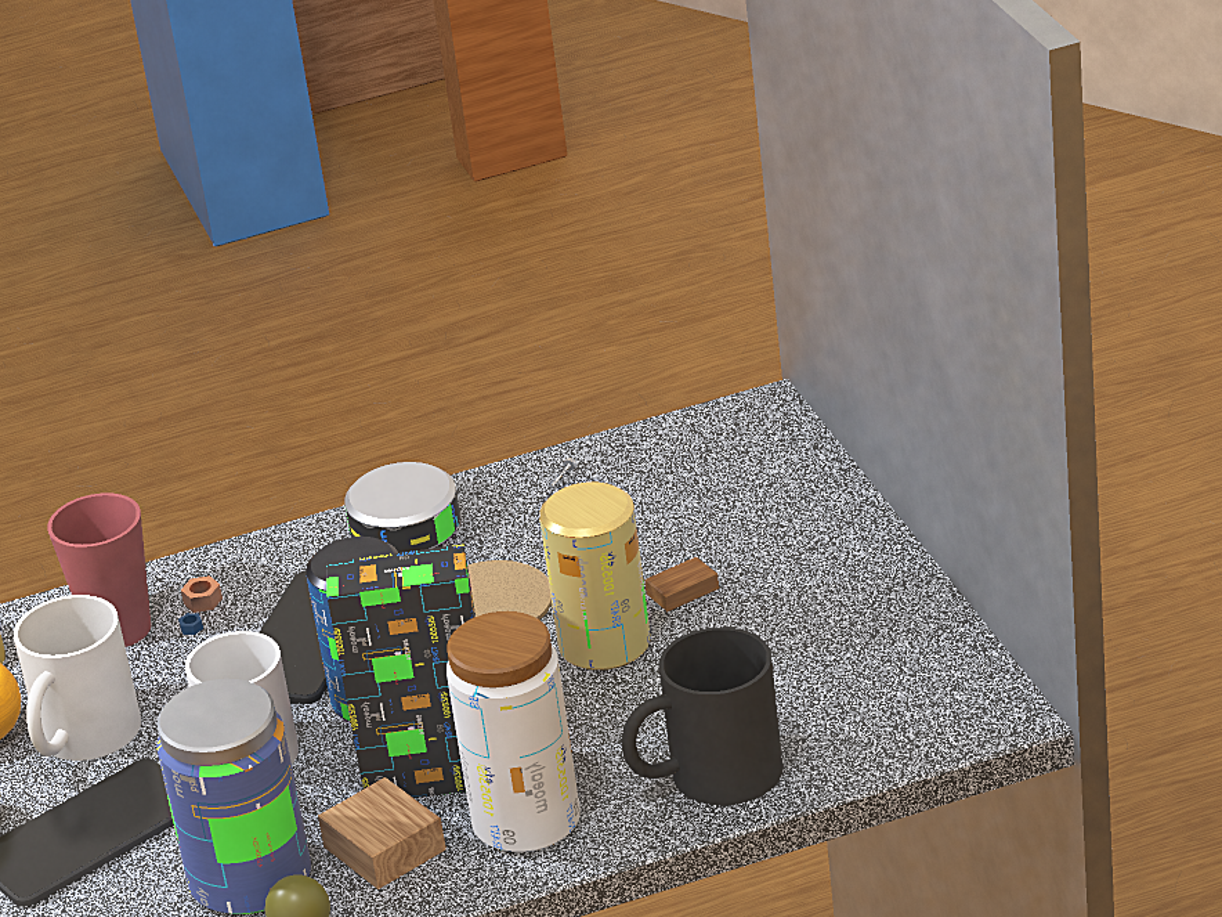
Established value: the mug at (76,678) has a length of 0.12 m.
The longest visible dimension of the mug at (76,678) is 0.12 m.
